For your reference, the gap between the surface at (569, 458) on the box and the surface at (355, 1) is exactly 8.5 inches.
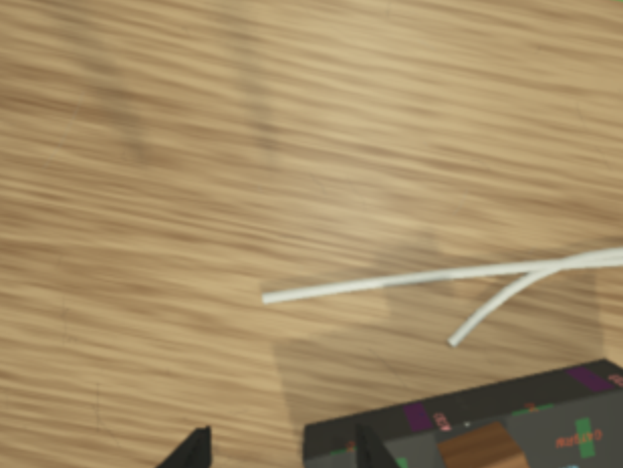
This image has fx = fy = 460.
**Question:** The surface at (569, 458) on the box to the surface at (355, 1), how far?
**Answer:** 8.5 inches

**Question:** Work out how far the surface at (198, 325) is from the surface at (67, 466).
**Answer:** 3.9 inches

